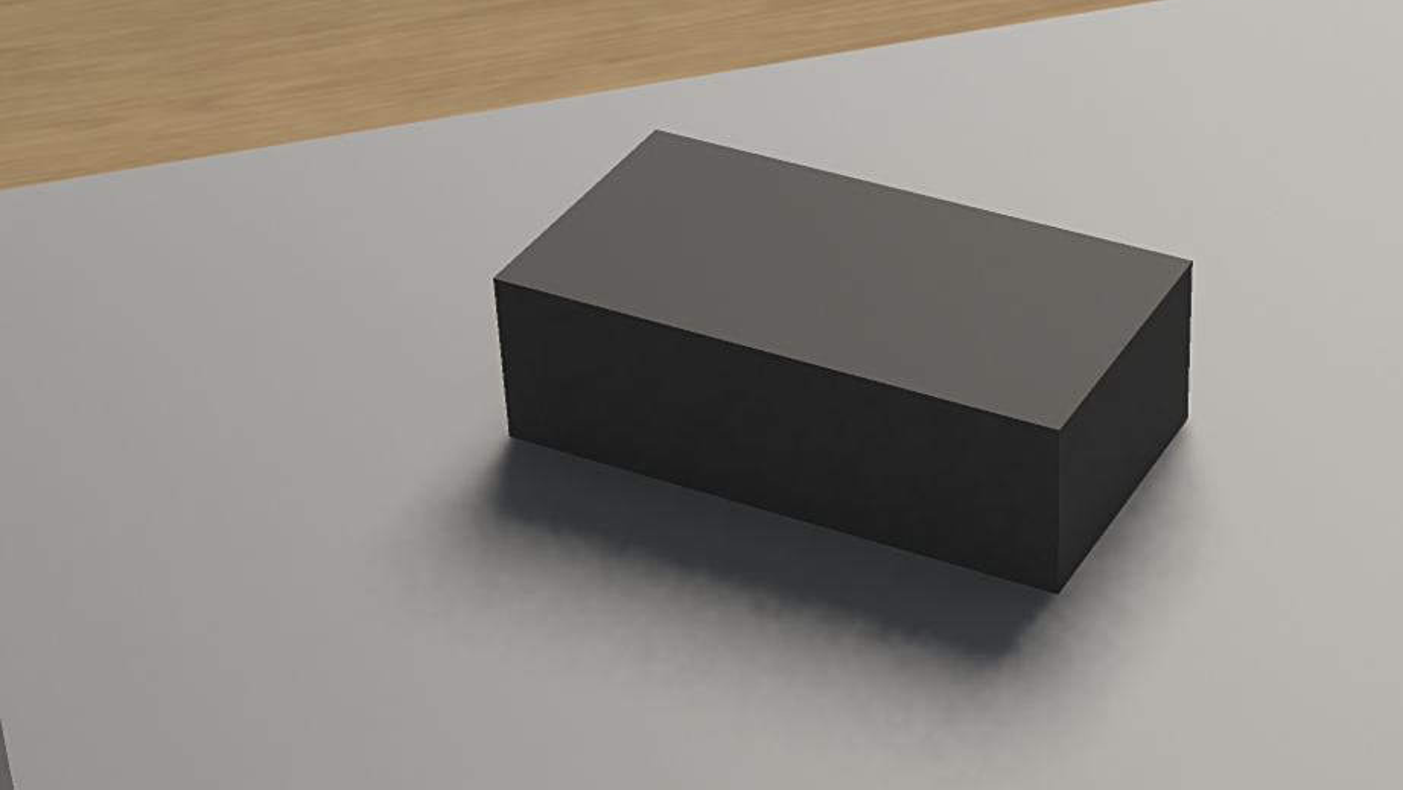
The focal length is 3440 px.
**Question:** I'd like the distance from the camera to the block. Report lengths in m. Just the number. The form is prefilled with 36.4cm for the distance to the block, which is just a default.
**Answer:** 0.381

